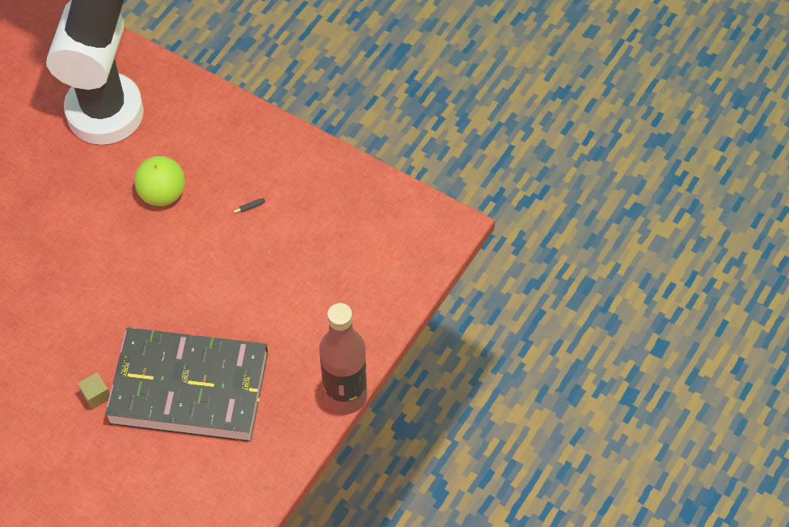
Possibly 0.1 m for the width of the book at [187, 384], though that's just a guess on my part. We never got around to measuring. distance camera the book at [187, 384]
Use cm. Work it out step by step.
Real span ~ 14.1 cm
Opposite edges: (180, 432), (192, 335)
Apparent span = sqrt((192 - 180)**2 + (432 - 335)**2) = 98 px
Focal length ~ 1510 px
Distance = focal length * real span / apparent span = 1510 * 14.1 / 98 = 217.3 cm
